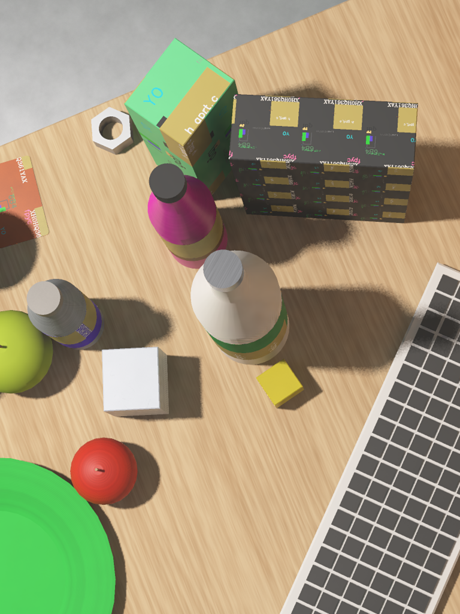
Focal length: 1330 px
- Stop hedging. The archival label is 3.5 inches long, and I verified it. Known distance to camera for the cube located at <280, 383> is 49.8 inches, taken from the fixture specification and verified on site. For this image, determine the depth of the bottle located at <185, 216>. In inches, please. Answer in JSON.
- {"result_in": 45.5}
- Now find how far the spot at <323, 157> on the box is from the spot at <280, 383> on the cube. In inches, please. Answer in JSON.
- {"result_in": 9.8}
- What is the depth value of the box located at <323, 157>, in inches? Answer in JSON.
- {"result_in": 44}
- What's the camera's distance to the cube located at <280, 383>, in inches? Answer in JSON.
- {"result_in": 49.8}
